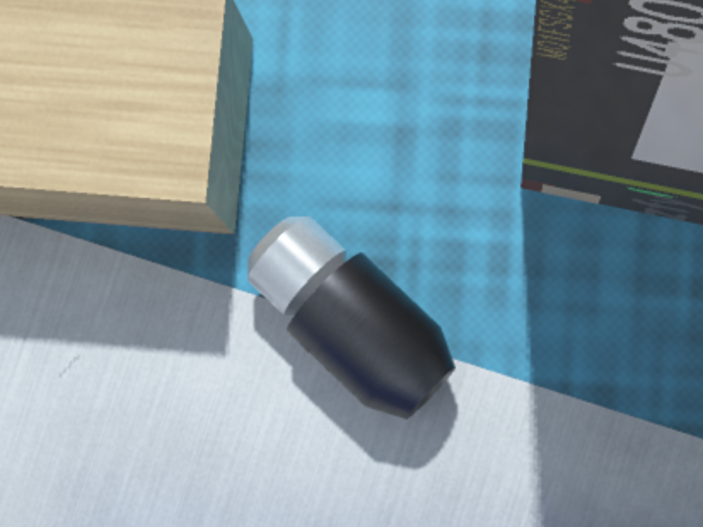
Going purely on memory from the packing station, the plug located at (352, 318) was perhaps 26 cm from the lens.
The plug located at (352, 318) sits 32 cm from the camera.
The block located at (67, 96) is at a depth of 31 cm.
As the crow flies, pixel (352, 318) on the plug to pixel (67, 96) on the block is 6 cm.
